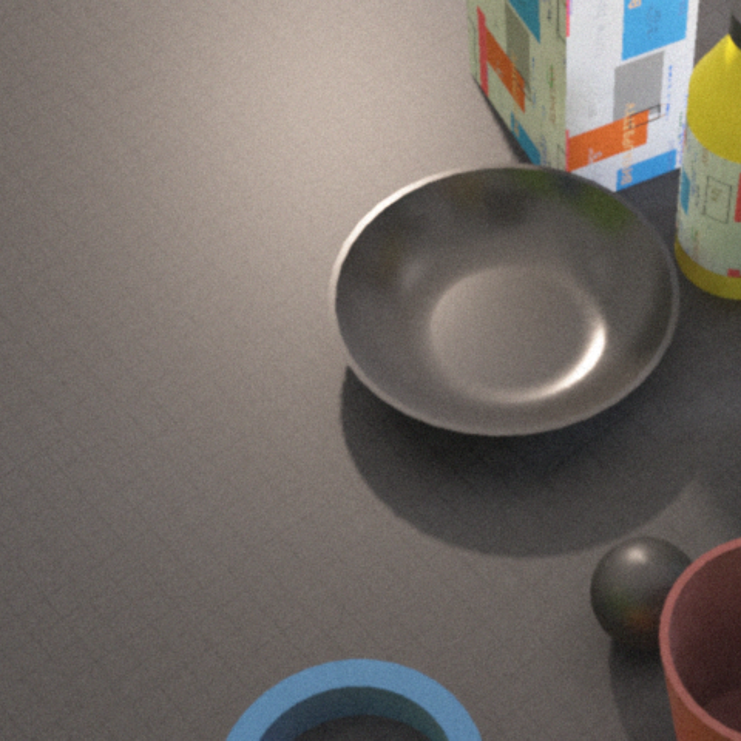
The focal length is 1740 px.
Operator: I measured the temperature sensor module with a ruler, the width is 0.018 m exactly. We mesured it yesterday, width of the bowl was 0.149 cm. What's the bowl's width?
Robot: I think there's been a mix-up: it looks like 0.149 m, not 0.149 cm.
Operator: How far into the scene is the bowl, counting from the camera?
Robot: 0.776 m
